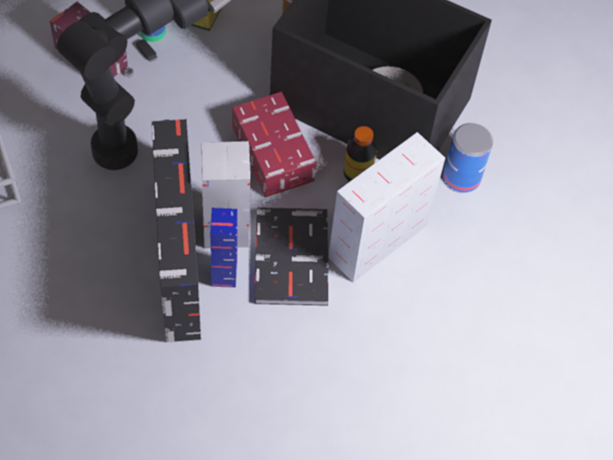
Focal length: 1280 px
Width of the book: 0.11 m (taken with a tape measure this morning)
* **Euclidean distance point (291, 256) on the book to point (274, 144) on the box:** 0.19 m
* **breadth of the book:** 0.11 m
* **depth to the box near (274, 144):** 2.01 m
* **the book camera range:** 1.96 m
